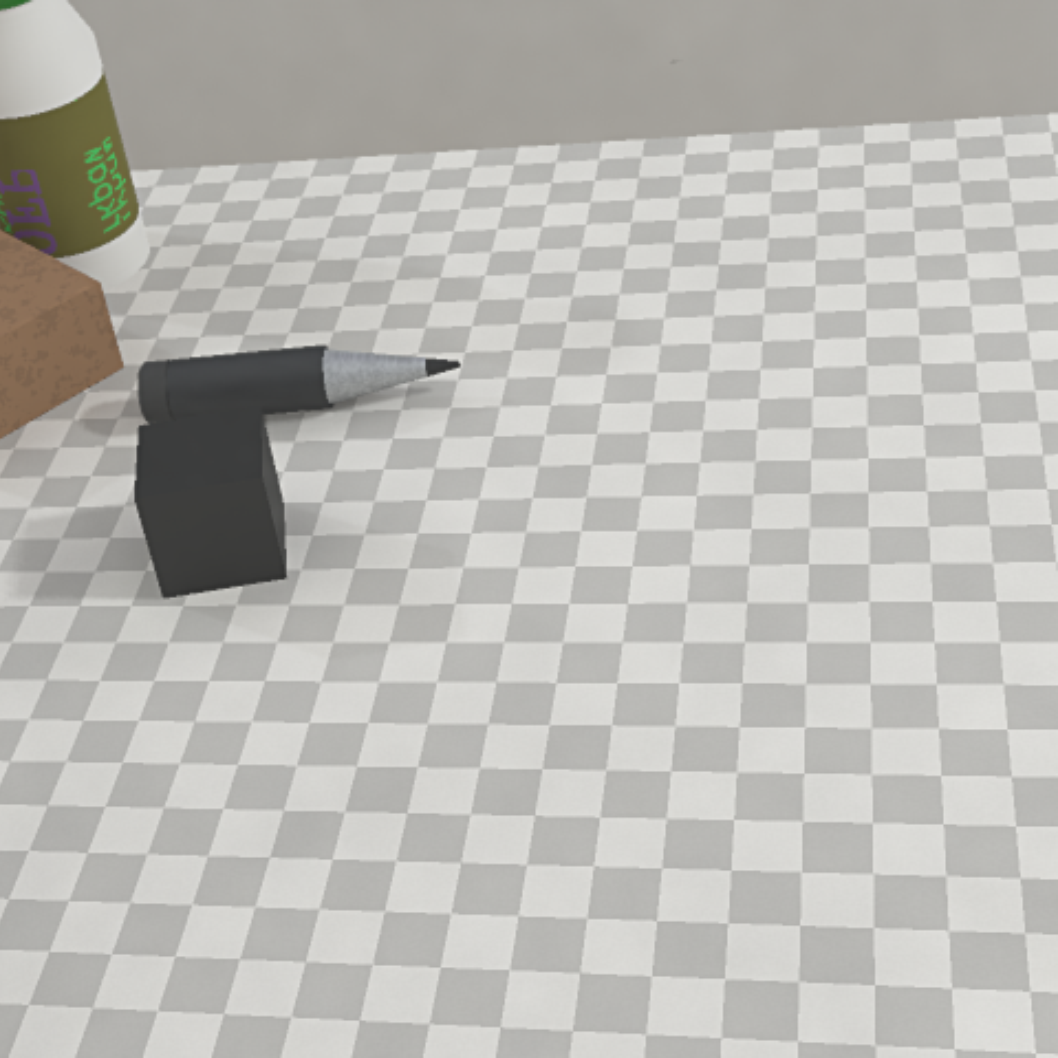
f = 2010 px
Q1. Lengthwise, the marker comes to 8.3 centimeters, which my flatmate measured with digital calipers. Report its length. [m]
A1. 0.083

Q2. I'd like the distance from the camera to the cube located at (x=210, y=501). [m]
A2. 0.459

